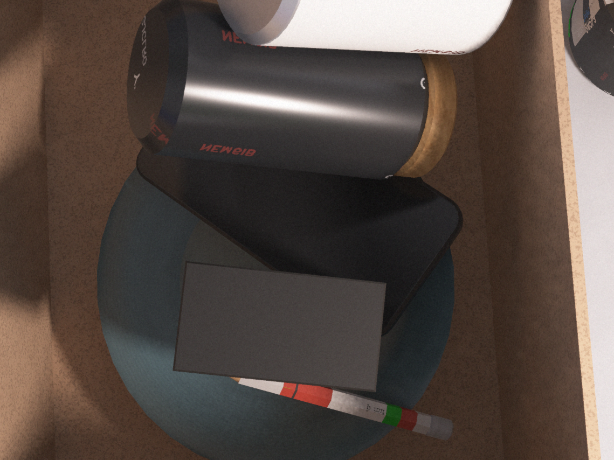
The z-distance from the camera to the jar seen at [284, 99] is 20 inches.
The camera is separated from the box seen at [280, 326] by 19 inches.
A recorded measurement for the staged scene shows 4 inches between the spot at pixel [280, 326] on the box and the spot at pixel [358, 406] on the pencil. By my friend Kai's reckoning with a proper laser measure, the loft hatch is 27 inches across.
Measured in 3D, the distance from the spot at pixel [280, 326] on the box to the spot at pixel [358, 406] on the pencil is 4 inches.
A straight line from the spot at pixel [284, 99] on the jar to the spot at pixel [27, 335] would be 8 inches long.
